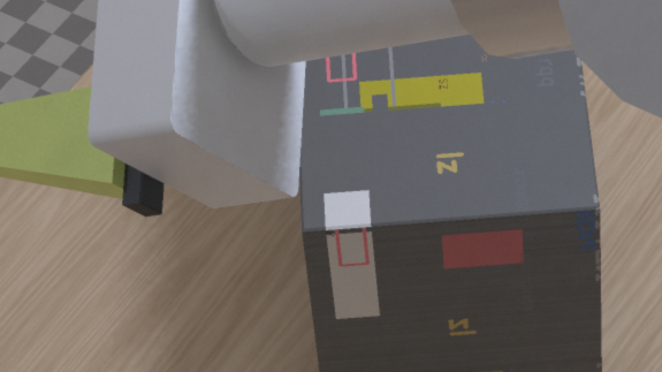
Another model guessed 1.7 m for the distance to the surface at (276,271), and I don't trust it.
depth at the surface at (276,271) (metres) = 1.161
